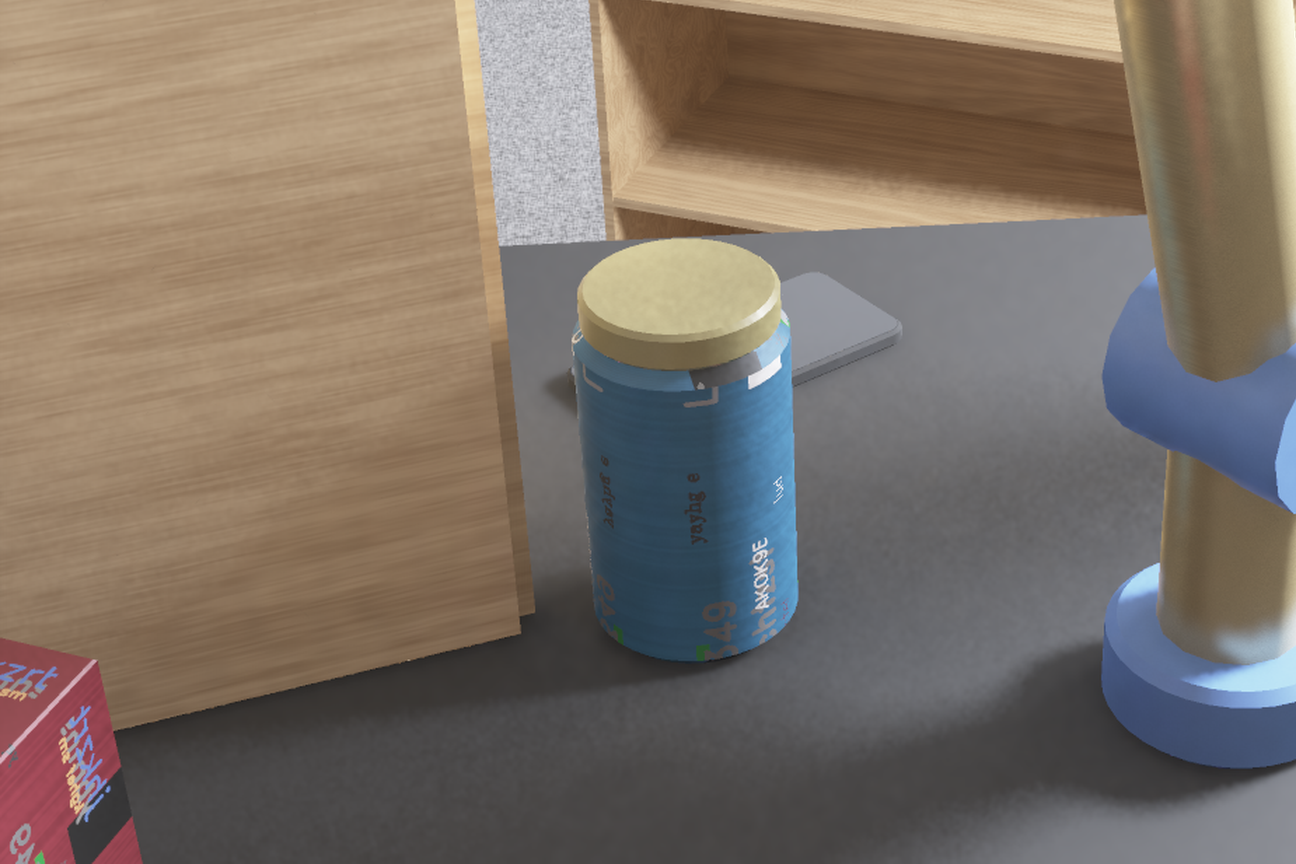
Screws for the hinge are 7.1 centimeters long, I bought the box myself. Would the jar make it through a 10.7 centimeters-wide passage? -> Yep
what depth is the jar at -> ~84.1 centimeters
